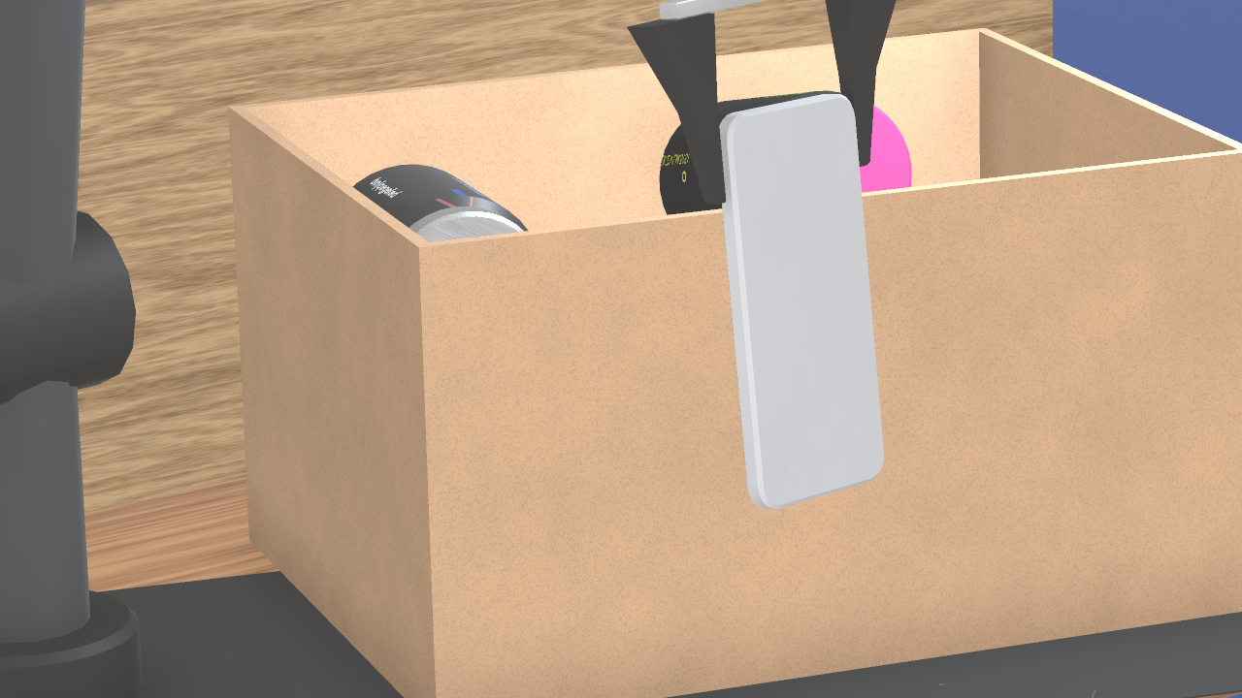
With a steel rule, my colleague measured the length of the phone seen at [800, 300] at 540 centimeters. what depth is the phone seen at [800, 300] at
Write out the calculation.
540 centimeters can't be right, so I'll go by the picture.
Physical size ≈ 14.3 cm
Opposite edges: (783, 102), (817, 496)
Size in the image = sqrt((817 - 783)^2 + (496 - 102)^2) = 395 px
Focal length ≈ 4870 px
Depth = focal length * physical size / size in the image = 4870 * 14.3 / 395 = 176.3 cm
